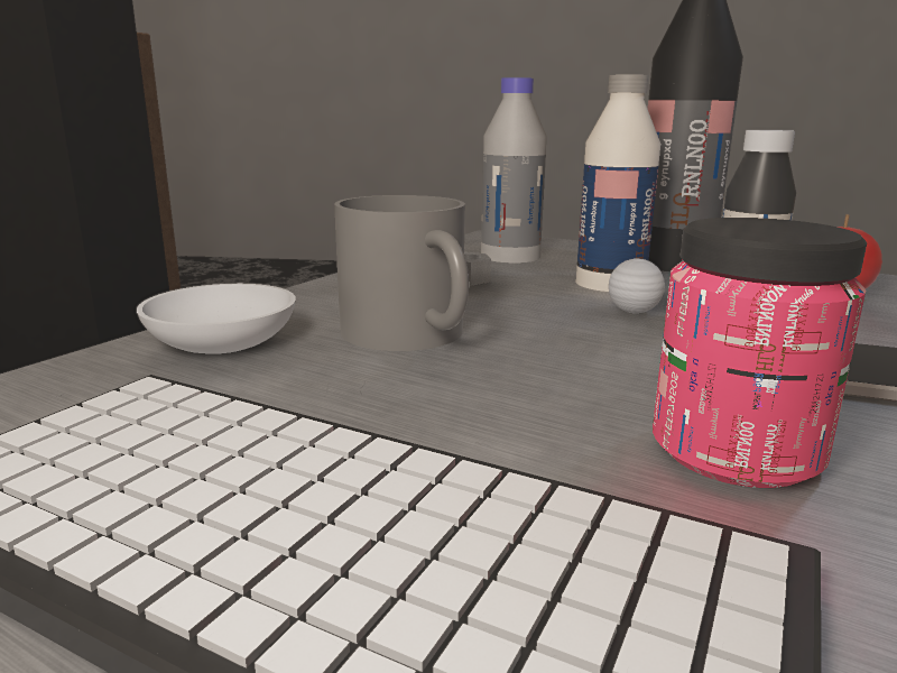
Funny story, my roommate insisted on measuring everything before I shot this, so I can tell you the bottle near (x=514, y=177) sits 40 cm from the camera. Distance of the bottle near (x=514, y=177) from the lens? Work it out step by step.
Depth ≈ 40.0 cm (given)
So the depth is 40.0 cm.
